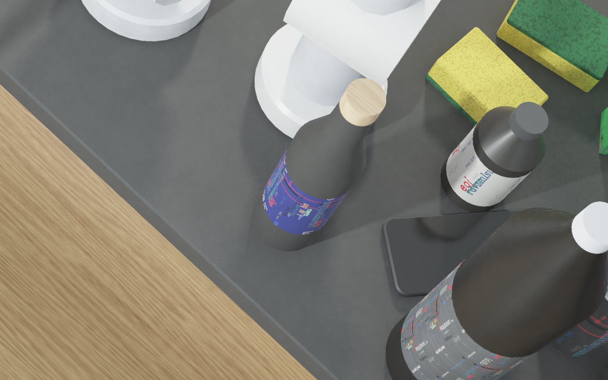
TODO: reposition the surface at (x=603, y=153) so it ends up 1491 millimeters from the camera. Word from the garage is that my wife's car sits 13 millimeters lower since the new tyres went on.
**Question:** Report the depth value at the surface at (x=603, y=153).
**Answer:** 1219 millimeters

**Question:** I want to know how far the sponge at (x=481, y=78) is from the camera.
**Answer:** 1179 millimeters

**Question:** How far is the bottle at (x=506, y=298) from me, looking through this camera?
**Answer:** 864 millimeters

